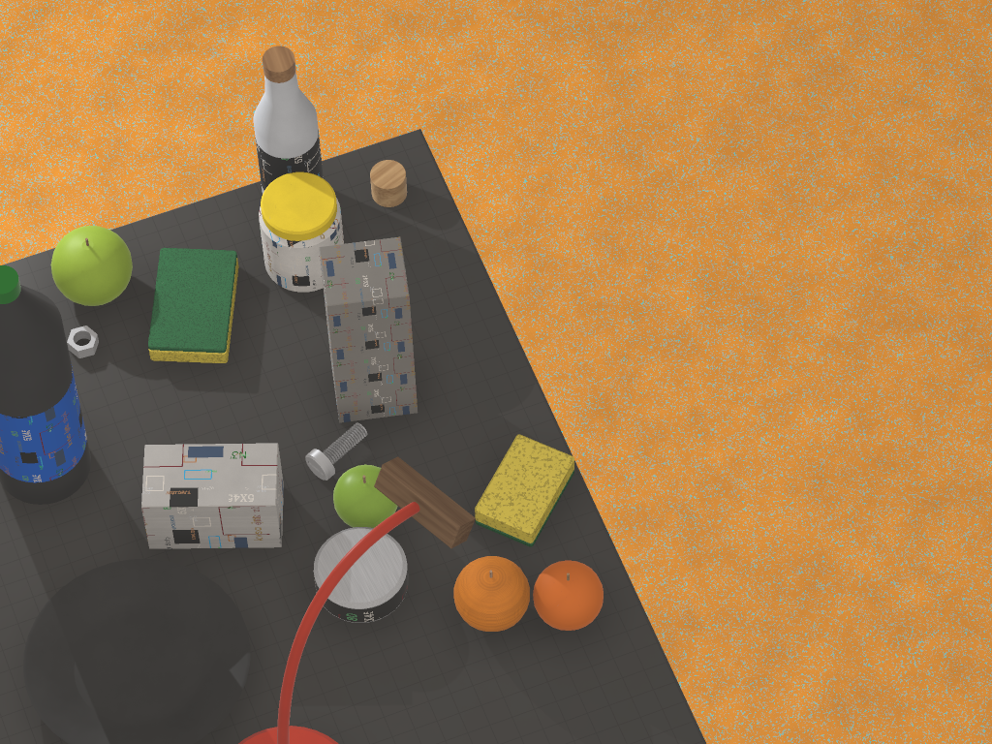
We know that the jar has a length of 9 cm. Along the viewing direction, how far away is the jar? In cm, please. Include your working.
Physical size ≈ 9.0 cm (your figure)
Opposite edges: (295, 172), (308, 291)
Size in the image = sqrt((308 - 295)^2 + (291 - 172)^2) = 120 px
Focal length ≈ 3910 px
Depth = focal length * physical size / size in the image = 3910 * 9.0 / 120 = 293.2 cm
